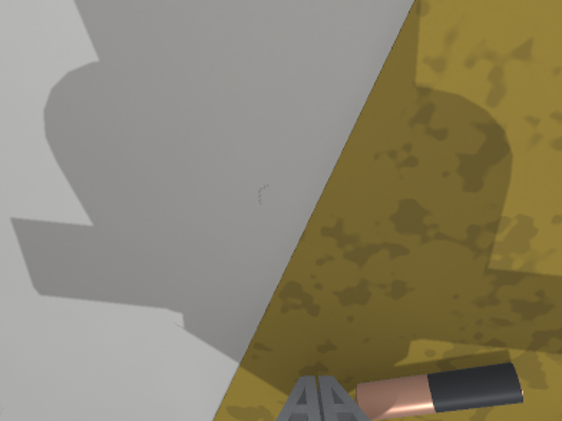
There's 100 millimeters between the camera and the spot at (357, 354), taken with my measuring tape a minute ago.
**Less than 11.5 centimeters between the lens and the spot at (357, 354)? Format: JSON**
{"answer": true}

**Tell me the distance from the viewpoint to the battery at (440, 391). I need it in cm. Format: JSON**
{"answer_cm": 9.4}

